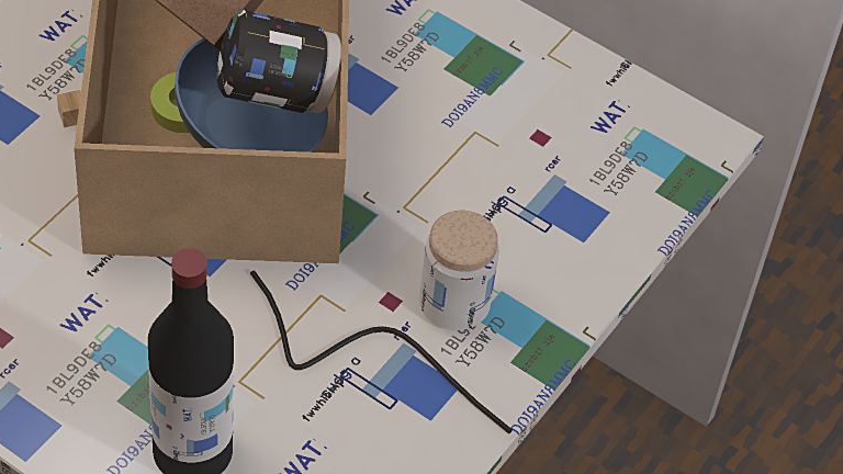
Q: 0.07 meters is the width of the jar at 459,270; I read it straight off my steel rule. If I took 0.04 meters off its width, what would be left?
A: That comes to 0.03 meters.
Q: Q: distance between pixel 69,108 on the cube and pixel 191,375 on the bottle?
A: Going straight from pixel 69,108 on the cube to pixel 191,375 on the bottle covers 0.5 meters.
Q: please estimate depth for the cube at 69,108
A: The camera sees the cube at 69,108 at a depth of 2.34 meters.
